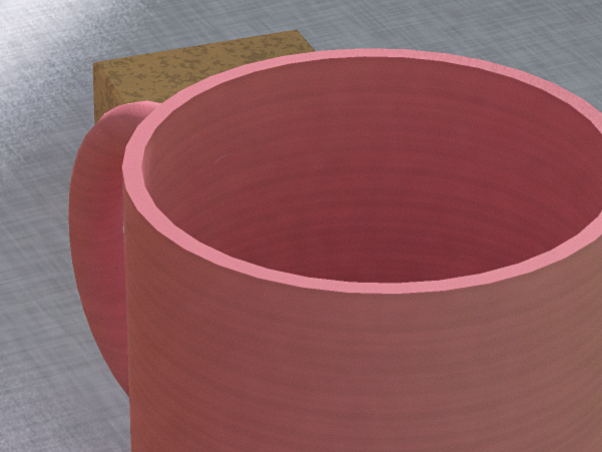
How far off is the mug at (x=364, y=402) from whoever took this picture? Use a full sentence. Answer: The camera is separated from the mug at (x=364, y=402) by 46.7 cm.
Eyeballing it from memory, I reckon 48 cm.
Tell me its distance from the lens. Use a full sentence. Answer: The camera sees the mug at (x=364, y=402) at a depth of 46.7 cm.
